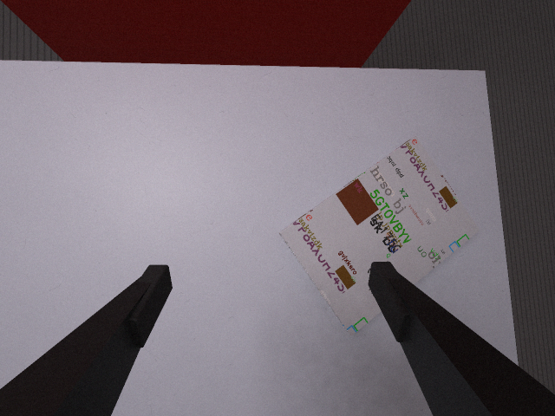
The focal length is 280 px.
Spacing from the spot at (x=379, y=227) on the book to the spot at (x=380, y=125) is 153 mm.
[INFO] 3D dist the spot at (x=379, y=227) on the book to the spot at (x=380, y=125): 153 mm
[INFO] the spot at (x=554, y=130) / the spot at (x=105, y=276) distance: 2132 mm
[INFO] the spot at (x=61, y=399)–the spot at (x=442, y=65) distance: 1827 mm
